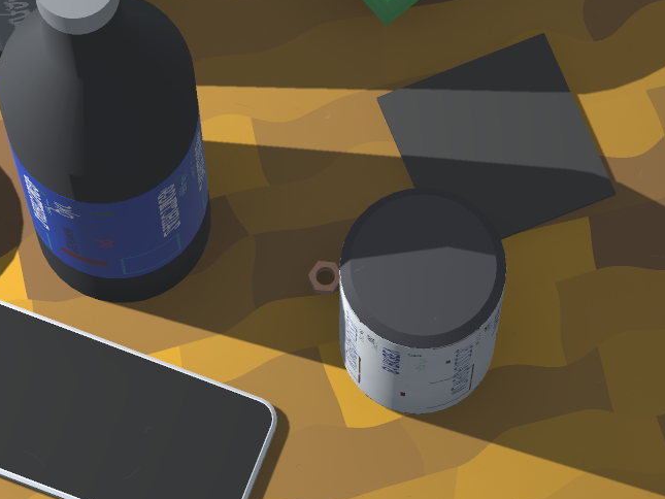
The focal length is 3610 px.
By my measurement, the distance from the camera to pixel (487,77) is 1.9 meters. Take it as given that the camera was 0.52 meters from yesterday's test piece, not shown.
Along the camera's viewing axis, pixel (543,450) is 1.85 meters out.
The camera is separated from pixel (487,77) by 1.9 meters.
